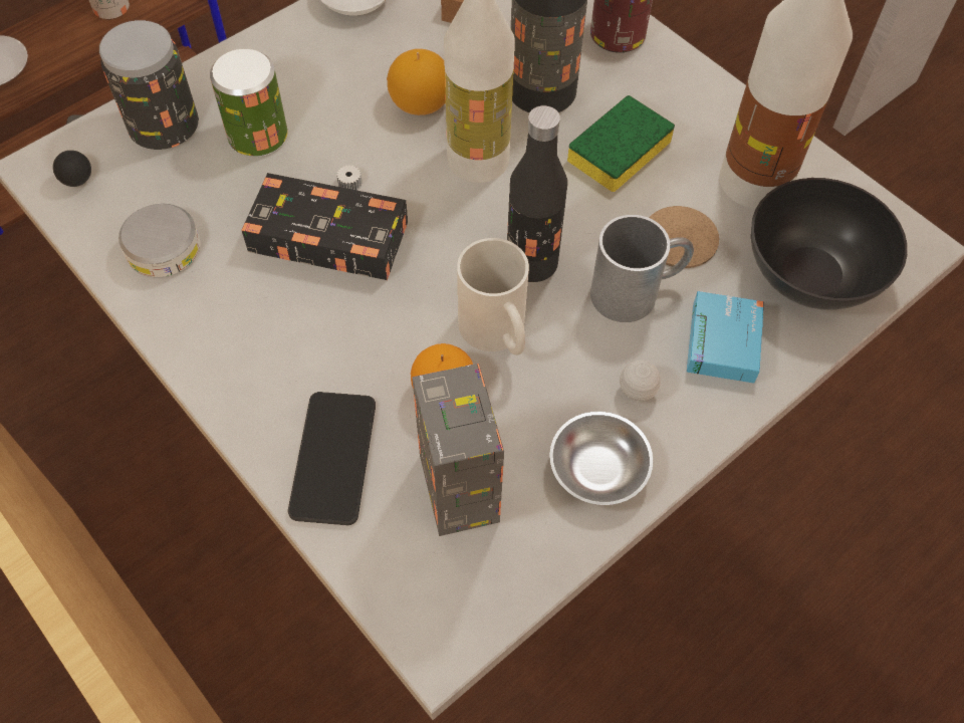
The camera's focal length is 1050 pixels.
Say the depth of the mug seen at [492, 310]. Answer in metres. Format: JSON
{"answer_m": 1.068}
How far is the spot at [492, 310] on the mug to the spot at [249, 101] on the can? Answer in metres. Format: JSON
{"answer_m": 0.391}
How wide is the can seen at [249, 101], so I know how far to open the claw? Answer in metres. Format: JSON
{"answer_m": 0.072}
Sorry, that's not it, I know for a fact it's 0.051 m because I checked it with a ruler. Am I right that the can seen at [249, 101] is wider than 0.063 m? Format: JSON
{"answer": false}
